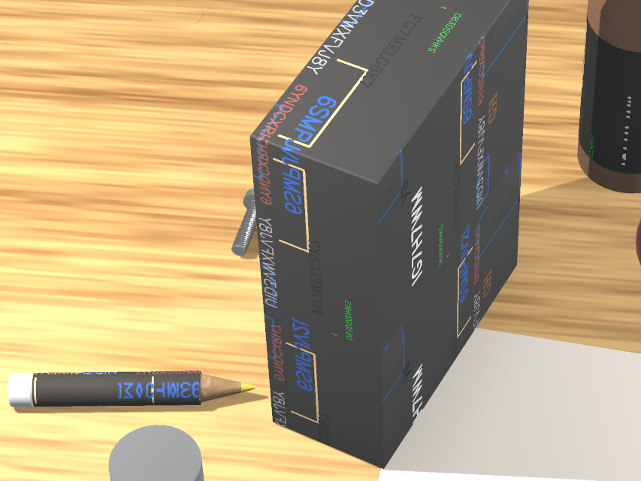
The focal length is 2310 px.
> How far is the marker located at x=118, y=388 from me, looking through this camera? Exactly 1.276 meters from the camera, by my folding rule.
1.276 meters.
